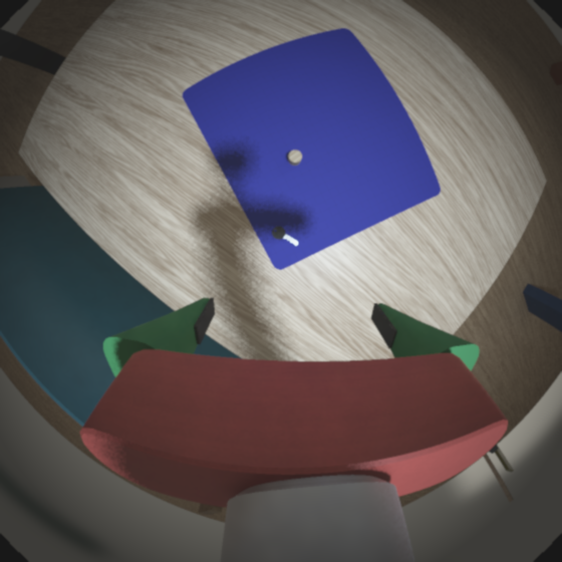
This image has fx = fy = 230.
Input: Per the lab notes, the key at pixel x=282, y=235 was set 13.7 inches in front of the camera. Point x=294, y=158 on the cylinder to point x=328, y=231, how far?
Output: roughly 4.8 inches
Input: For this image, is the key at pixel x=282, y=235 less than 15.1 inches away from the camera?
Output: yes
